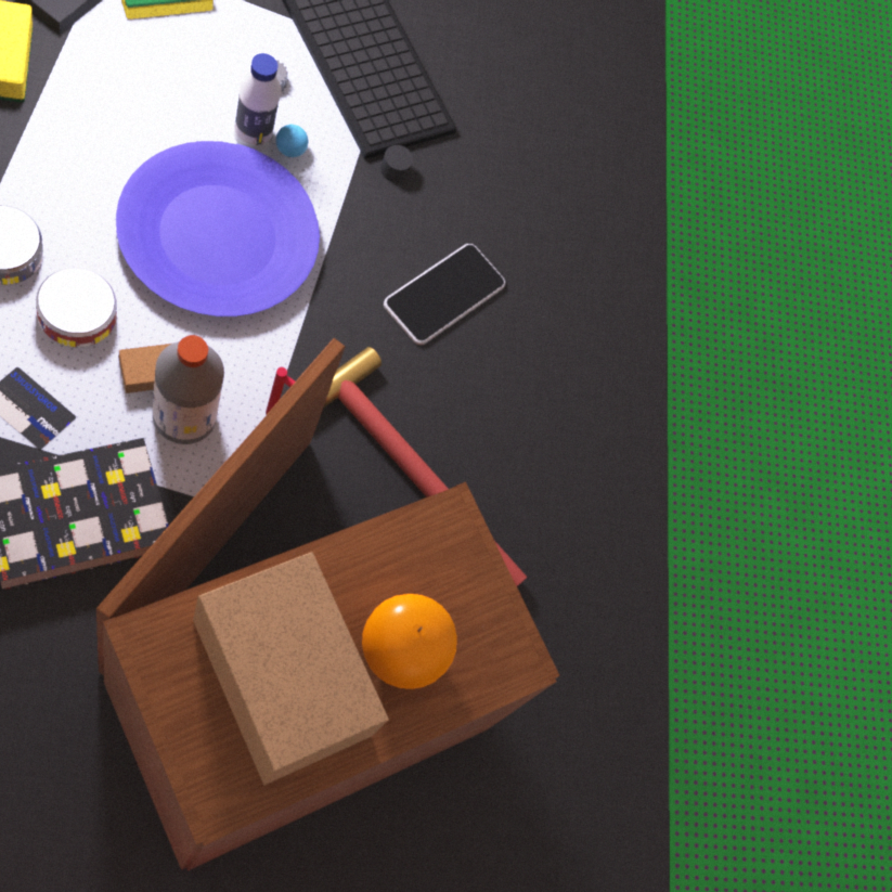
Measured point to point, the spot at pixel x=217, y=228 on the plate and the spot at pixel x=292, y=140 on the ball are 0.14 metres apart.
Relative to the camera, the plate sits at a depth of 1.6 metres.
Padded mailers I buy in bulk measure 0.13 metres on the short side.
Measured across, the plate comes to 0.23 metres.
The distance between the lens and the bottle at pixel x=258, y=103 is 1.56 metres.
